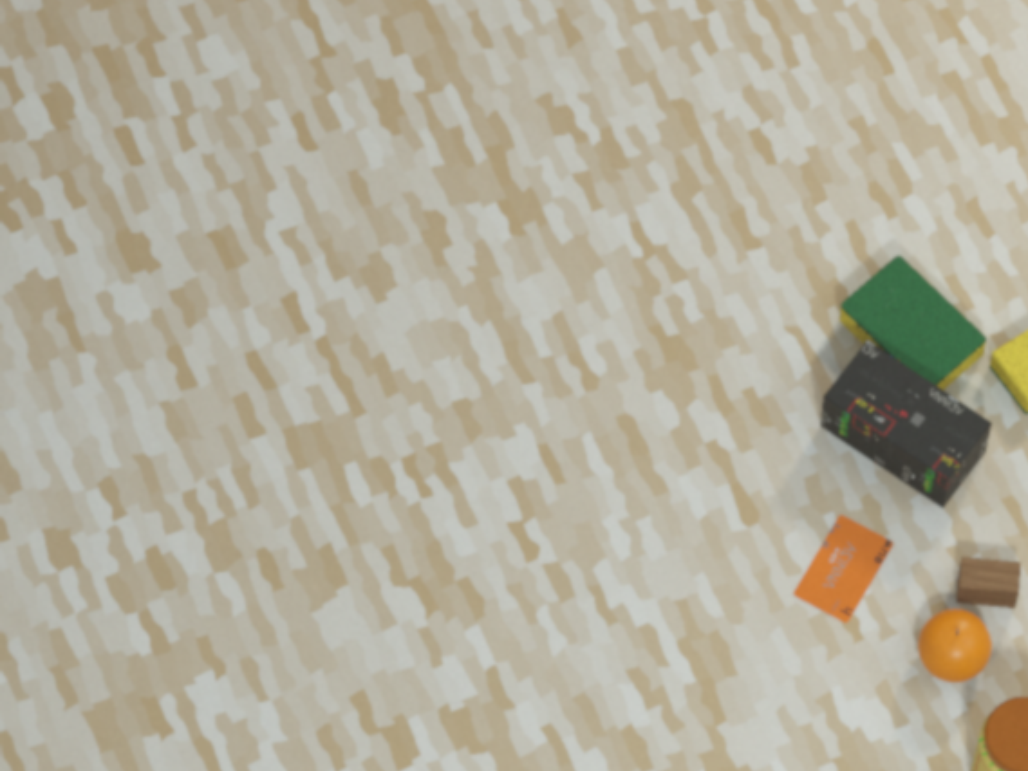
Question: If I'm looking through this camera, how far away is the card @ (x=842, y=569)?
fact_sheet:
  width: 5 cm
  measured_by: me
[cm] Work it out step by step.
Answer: True size ≈ 5.0 cm (given)
Edges: (816, 552), (869, 584)
Size in the image = √((869 - 816)² + (584 - 552)²) = 62 px
Focal length ≈ 3800 px
Depth = focal length · true size / size in the image = 3800 · 5.0 / 62 = 306.5 cm
